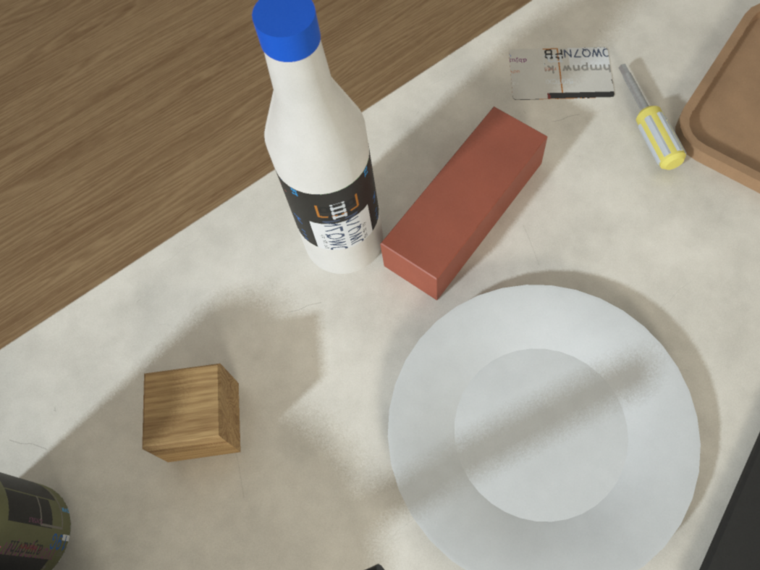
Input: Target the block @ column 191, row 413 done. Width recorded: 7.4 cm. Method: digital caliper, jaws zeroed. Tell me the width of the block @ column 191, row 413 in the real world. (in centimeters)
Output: 7.4 cm
